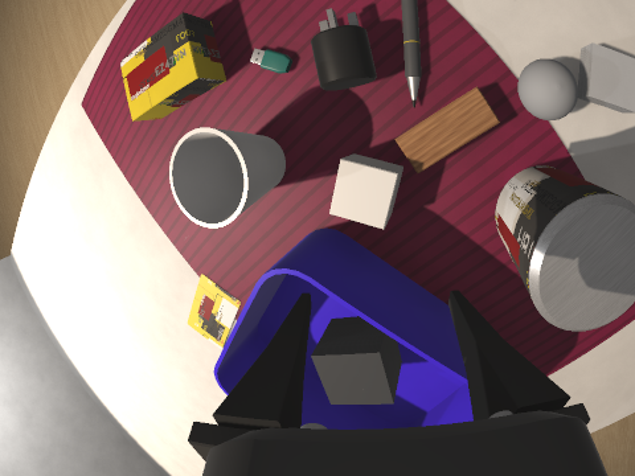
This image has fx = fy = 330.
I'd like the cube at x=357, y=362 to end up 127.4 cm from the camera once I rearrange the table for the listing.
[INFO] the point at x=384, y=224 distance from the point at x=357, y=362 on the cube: 10.8 cm
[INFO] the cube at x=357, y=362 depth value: 24 cm
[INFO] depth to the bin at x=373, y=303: 21.1 cm
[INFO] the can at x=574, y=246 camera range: 11.7 cm
